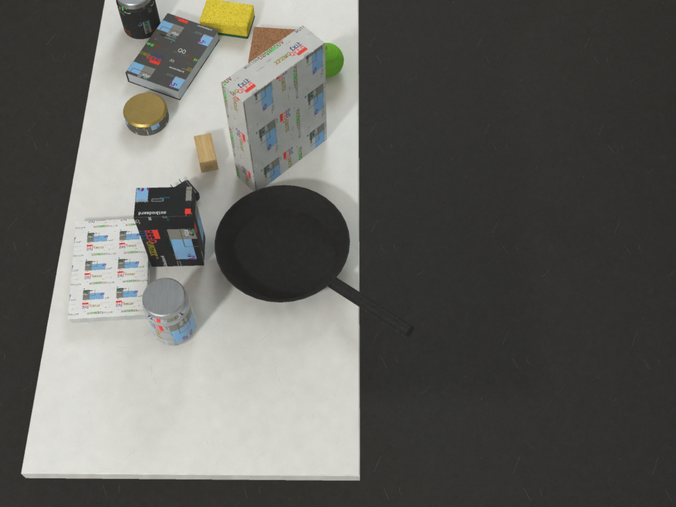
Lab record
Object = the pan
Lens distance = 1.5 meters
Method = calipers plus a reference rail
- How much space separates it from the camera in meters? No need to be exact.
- 1.5 meters
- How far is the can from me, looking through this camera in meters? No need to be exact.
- Roughly 1.6 meters
